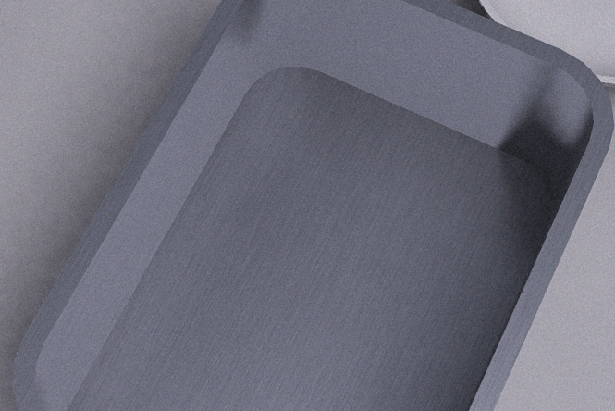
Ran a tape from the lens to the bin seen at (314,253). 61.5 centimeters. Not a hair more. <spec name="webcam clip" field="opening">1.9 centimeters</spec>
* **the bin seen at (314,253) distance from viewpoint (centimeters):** 61.5
